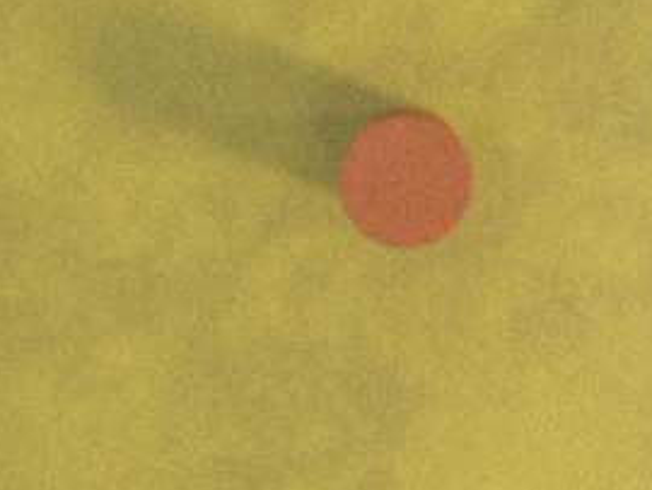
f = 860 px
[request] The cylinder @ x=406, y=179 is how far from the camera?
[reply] approximately 176 millimeters
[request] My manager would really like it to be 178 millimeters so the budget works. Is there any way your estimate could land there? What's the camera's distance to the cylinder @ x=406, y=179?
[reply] approximately 176 millimeters
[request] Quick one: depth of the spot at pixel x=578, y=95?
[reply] approximately 207 millimeters
